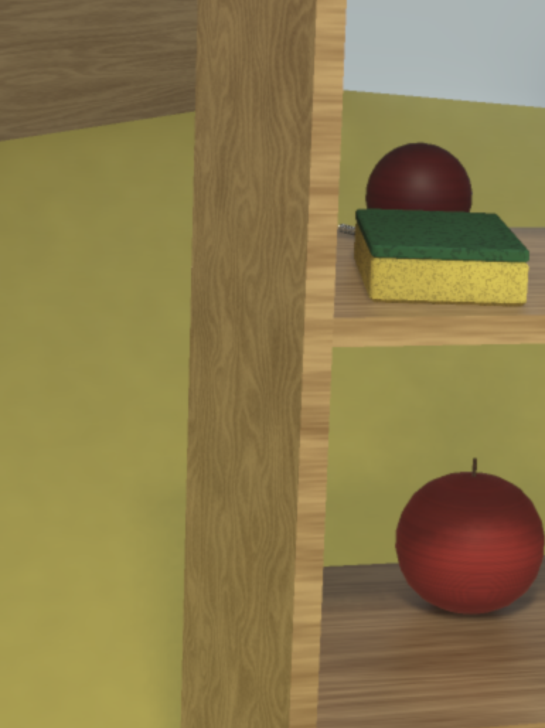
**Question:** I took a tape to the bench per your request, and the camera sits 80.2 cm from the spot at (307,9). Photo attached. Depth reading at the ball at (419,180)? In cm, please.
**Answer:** 95.6

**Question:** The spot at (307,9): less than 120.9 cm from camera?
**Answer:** Yes.

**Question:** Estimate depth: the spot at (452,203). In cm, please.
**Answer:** 96

